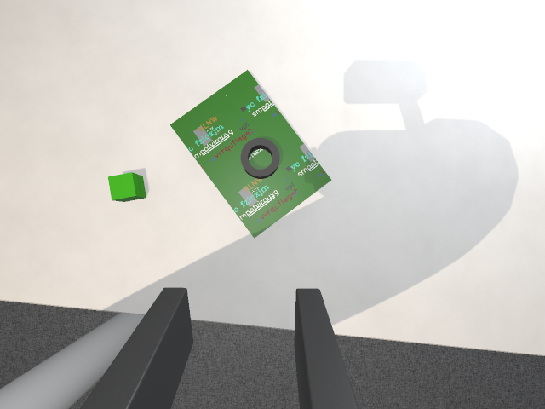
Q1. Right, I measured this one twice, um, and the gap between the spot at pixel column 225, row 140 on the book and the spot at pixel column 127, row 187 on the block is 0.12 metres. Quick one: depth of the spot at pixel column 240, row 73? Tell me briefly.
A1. 0.335 metres from the camera.

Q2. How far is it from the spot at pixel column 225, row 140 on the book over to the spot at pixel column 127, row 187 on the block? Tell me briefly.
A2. I get 0.12 metres.

